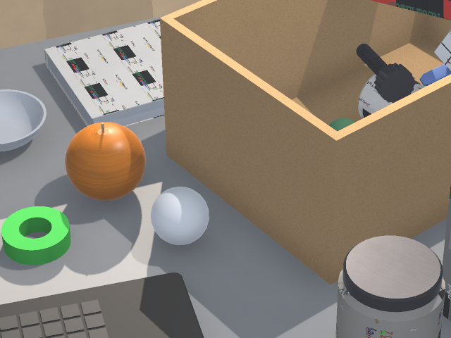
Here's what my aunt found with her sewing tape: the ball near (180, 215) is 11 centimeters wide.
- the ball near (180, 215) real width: 11 centimeters
